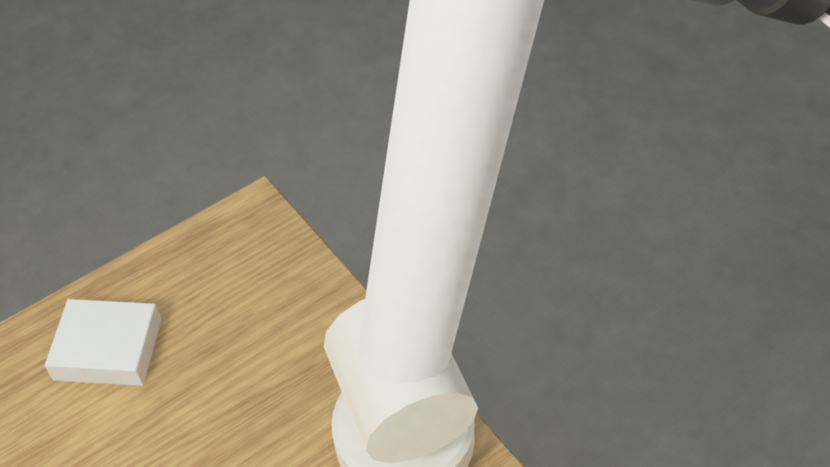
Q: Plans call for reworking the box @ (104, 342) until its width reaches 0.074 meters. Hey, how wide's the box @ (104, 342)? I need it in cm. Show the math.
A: Distance ≈ 82.2 cm
Opposite edges: (53, 339), (154, 345)
Apparent span = sqrt((154 - 53)^2 + (345 - 339)^2) = 101 px
Focal length ≈ 1060 px
True span = distance * apparent span / focal length = 82.2 * 101 / 1060 = 7.8 cm
